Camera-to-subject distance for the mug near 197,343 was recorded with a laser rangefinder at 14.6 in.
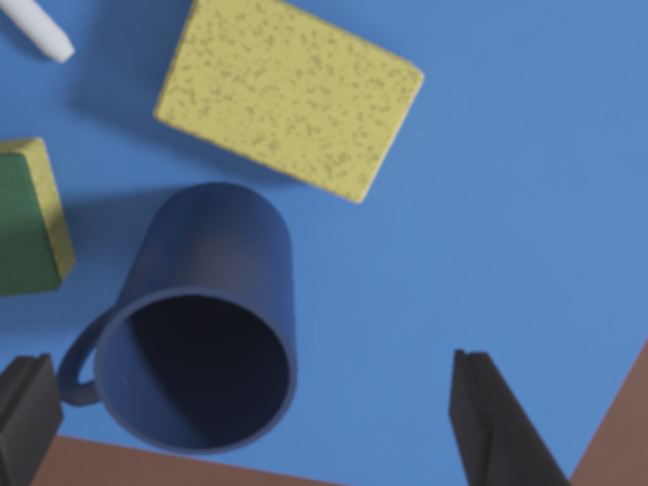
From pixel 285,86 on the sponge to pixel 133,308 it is 5 in.
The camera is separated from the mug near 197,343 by 14.6 in.
